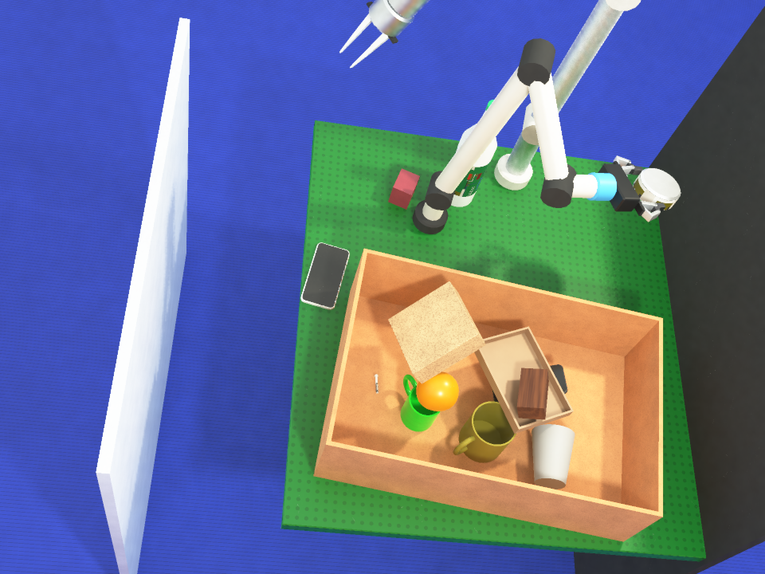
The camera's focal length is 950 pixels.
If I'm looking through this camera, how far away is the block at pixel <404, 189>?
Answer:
203 cm
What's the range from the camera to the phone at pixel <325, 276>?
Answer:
194 cm
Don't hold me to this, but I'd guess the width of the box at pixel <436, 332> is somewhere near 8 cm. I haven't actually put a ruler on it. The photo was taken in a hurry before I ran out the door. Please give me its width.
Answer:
14 cm
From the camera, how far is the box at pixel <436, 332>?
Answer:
171 cm
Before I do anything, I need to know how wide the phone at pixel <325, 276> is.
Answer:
7 cm
